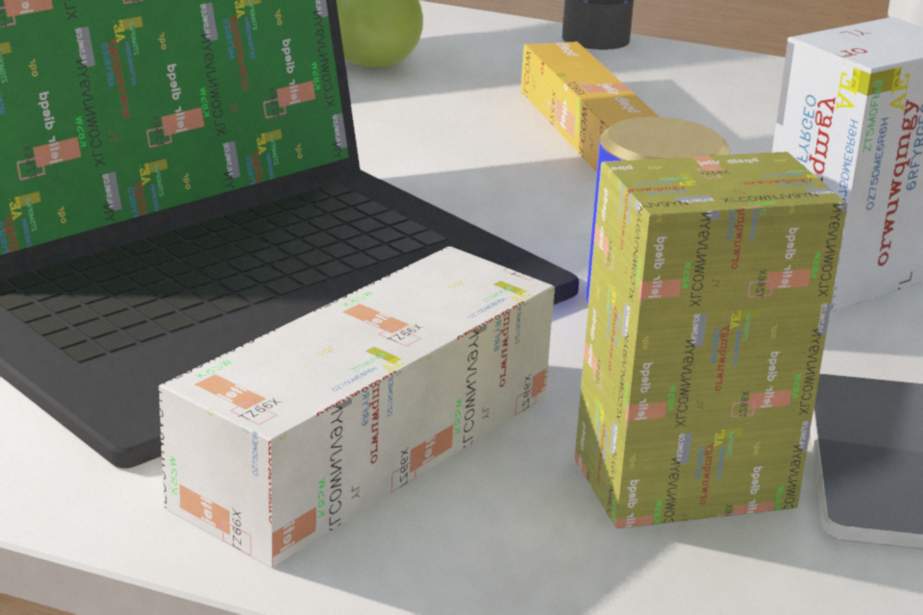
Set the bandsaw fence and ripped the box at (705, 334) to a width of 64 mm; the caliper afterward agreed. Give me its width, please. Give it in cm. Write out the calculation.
Real span ≈ 6.4 cm (from the question)
No estimate is needed, so the answer is 6.4 cm.
